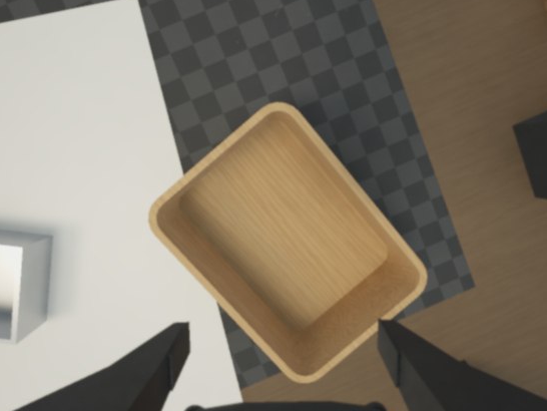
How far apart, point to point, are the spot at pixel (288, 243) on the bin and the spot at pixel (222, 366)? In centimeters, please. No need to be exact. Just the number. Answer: 15
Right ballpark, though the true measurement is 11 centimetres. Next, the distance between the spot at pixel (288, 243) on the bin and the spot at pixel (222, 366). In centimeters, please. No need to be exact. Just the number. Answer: 11
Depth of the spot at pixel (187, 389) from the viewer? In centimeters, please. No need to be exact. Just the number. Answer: 28
